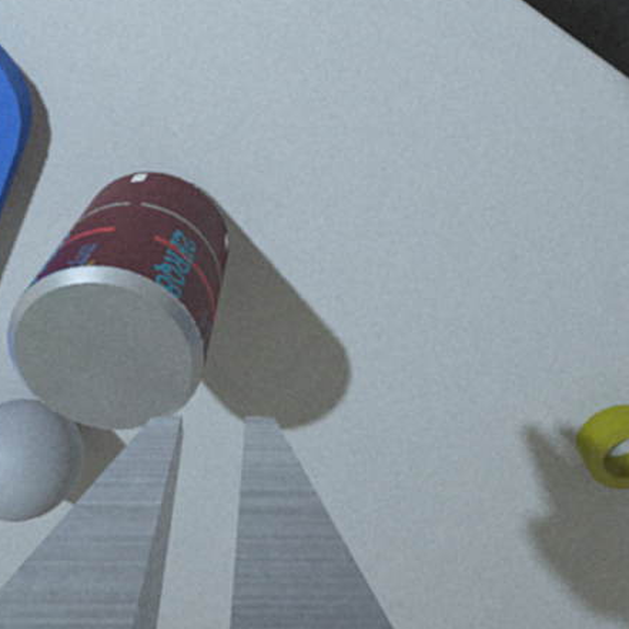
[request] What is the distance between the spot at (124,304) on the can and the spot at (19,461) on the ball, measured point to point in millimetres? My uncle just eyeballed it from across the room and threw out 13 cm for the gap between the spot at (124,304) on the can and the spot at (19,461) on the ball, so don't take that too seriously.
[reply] It's about 159 millimetres.
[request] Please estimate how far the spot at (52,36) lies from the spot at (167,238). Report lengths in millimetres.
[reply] I get 113 millimetres.
